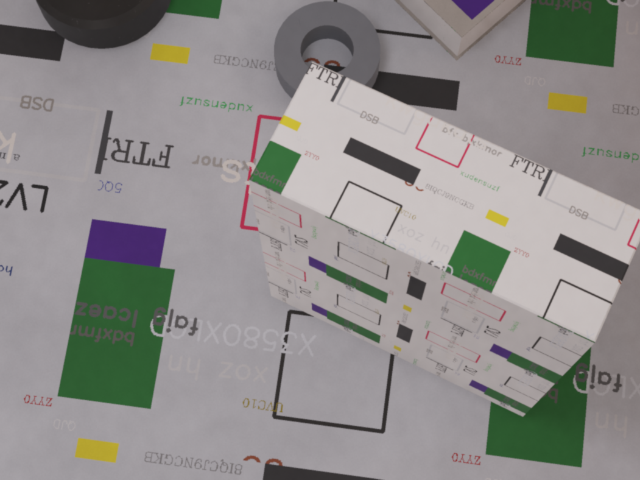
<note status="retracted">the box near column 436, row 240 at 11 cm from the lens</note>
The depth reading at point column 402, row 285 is 58.7 cm.
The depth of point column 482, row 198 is 54.2 cm.
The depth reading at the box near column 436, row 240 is 53.6 cm.
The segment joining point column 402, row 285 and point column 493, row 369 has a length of 9.4 cm.
